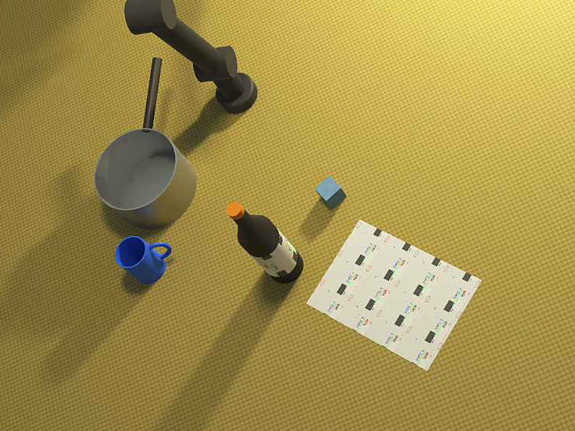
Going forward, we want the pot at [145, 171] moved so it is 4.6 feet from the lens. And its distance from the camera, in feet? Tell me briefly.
8.3 feet, roughly.
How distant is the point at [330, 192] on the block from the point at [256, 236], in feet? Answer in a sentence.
It's about 0.8 feet.
